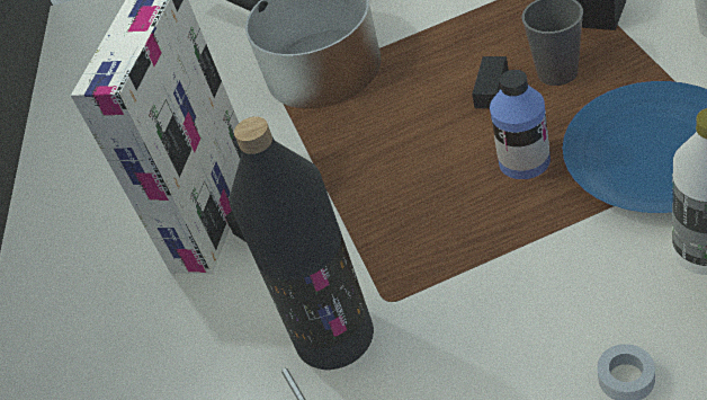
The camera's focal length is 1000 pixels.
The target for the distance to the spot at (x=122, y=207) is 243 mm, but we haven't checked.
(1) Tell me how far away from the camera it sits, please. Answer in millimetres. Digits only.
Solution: 1290
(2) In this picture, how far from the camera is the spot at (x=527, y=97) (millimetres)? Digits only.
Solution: 1101
